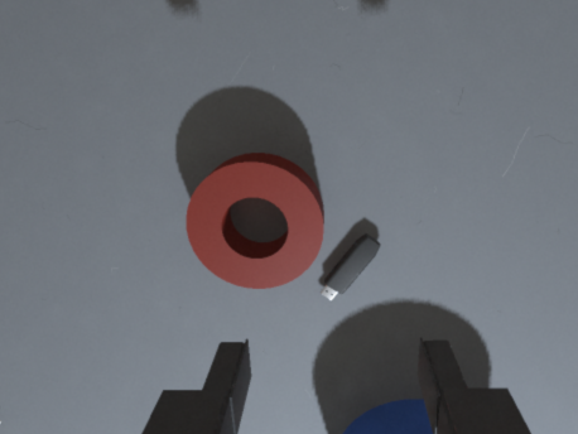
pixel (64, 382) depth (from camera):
27.4 centimetres
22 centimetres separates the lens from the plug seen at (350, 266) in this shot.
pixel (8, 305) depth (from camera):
25.7 centimetres
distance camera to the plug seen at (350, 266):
22 centimetres
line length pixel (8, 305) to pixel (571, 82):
32 centimetres
